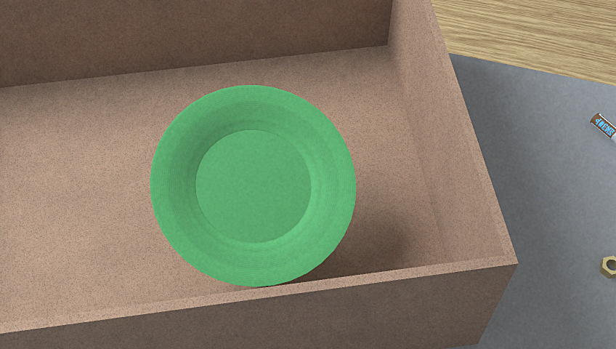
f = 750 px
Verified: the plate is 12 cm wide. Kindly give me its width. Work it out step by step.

Physical size = 12.0 cm (as stated)
There's nothing to calculate: the width is 12.0 cm.
